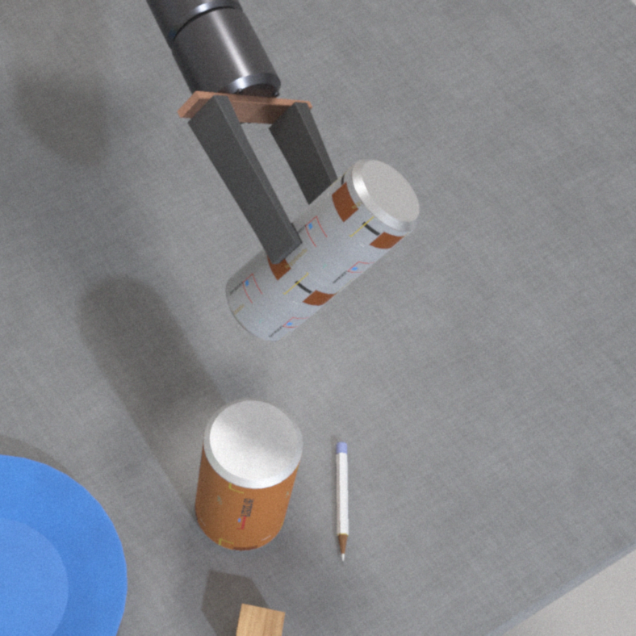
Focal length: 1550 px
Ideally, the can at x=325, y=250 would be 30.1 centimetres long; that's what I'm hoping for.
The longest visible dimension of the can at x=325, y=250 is 13.9 centimetres.
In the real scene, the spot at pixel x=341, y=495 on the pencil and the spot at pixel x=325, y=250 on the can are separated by 26.3 centimetres, point to point.
